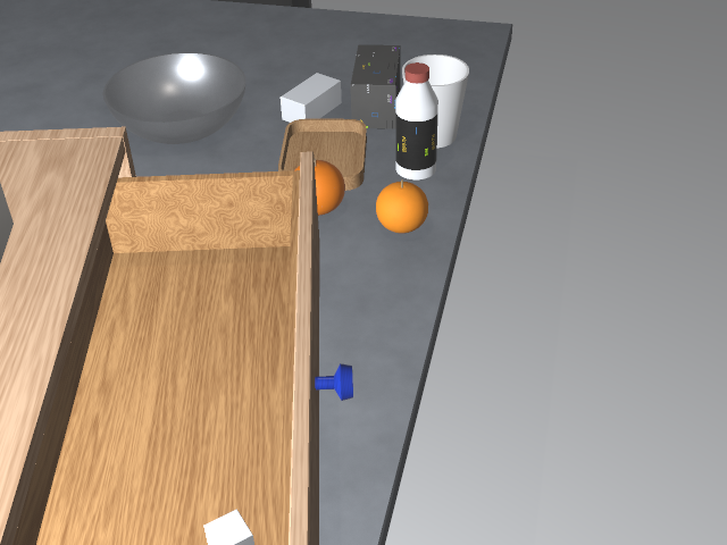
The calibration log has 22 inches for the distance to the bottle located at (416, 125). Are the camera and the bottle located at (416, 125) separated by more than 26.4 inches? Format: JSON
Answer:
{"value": false}
